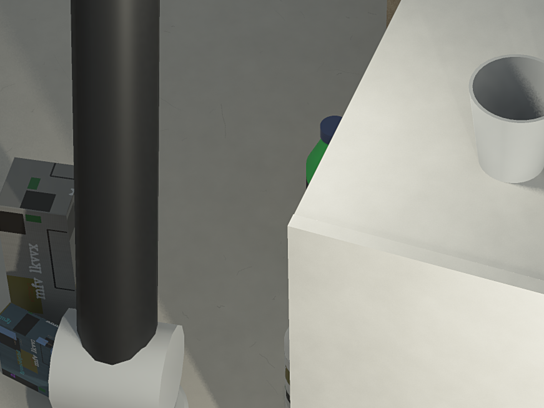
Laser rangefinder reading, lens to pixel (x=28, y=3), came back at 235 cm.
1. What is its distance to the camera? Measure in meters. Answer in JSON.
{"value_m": 2.35}
